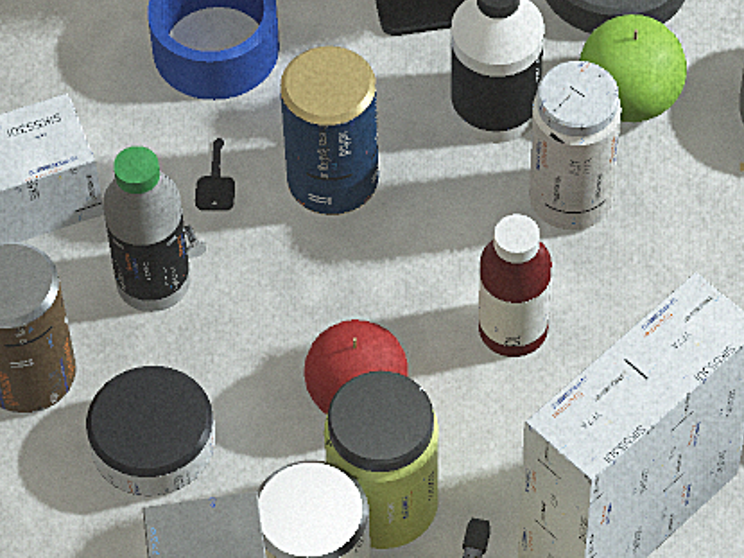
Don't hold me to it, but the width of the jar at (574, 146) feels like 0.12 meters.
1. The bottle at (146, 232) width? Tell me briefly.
Somewhere near 0.05 meters.
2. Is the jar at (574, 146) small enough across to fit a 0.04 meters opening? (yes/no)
no
